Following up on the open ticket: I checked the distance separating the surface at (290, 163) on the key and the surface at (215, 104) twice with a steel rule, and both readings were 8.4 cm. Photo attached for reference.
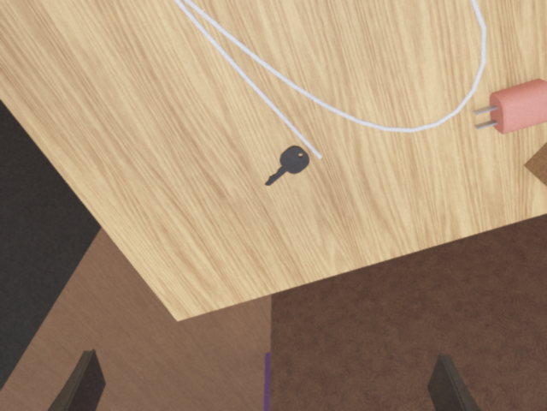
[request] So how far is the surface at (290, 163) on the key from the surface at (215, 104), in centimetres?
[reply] 8.4 cm.
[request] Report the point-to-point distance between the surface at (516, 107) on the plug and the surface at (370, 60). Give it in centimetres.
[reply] 11.9 cm.
